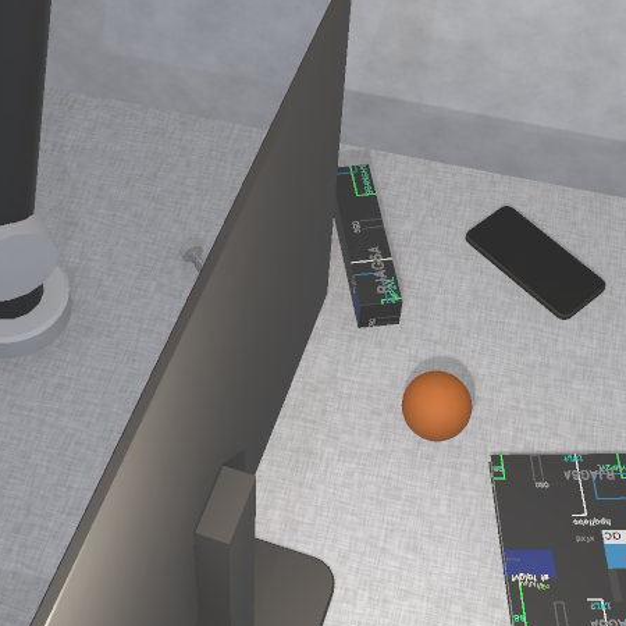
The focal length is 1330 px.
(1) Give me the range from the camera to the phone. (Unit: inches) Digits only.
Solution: 55.7
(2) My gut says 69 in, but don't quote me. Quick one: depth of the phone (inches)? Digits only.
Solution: 55.7
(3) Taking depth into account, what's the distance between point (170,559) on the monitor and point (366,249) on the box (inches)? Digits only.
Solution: 22.6
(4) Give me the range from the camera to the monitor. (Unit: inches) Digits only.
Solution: 34
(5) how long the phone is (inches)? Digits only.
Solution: 5.8
